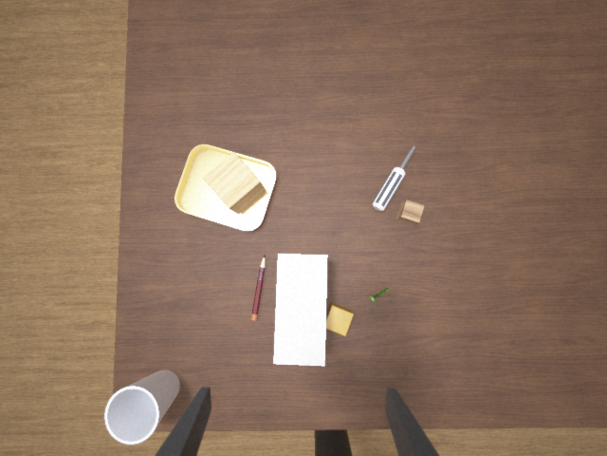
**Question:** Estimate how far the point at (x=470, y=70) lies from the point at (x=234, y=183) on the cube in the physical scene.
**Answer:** 42.6 cm

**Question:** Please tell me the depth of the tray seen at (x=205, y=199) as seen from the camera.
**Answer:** 46.6 cm

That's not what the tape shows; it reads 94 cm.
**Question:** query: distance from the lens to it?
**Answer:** 94 cm

